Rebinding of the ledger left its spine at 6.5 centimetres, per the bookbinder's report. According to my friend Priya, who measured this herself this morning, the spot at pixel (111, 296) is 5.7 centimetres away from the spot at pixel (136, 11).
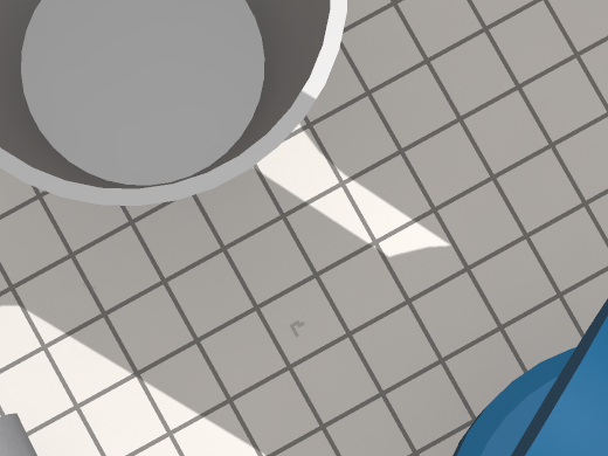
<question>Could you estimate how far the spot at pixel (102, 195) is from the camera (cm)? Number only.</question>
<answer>58.3</answer>
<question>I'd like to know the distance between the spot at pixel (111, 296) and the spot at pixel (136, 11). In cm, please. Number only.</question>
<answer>5.7</answer>
